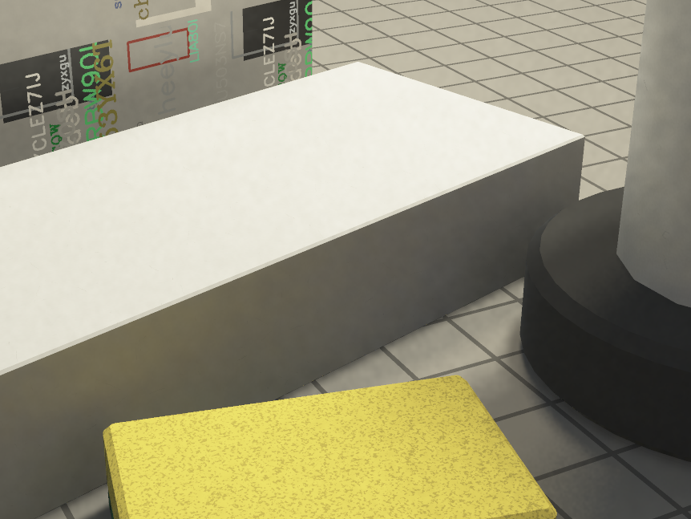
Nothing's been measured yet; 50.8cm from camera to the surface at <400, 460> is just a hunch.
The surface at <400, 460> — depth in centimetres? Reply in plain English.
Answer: 32cm, roughly.
